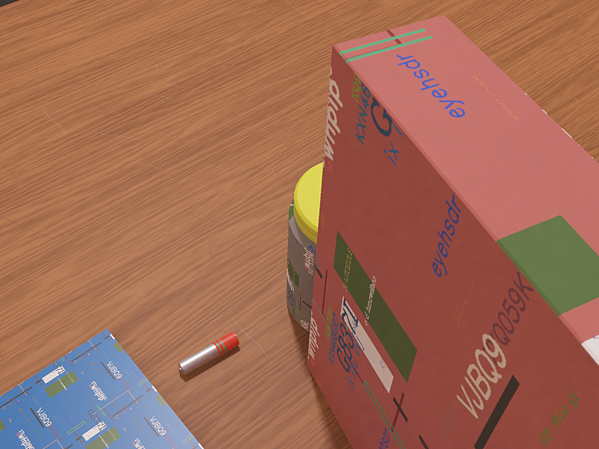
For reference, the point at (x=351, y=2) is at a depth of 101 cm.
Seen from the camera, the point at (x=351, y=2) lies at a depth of 101 cm.
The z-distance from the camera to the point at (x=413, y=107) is 34.1 cm.
